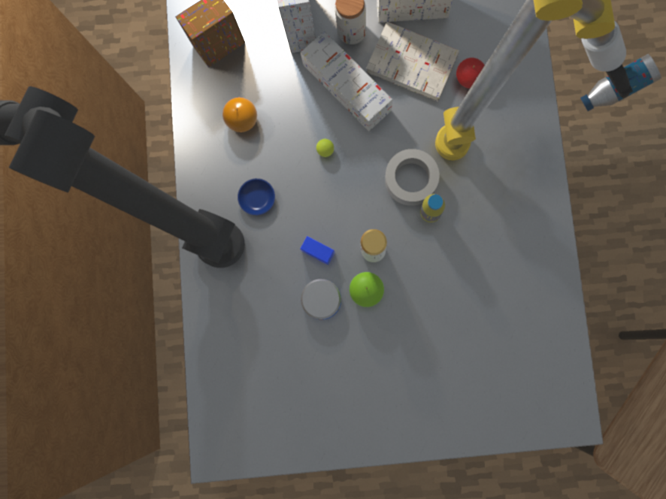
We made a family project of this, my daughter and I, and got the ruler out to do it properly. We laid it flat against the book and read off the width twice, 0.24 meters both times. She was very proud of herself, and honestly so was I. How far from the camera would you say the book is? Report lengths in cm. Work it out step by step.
Real size ≈ 24.0 cm (as stated)
Opposite edges: (375, 46), (448, 76)
Apparent size = √((448 - 375)² + (76 - 46)²) = 79 px
Focal length ≈ 730 px
Distance from the camera = focal length · real size / apparent size = 730 · 24.0 / 79 = 221.8 cm
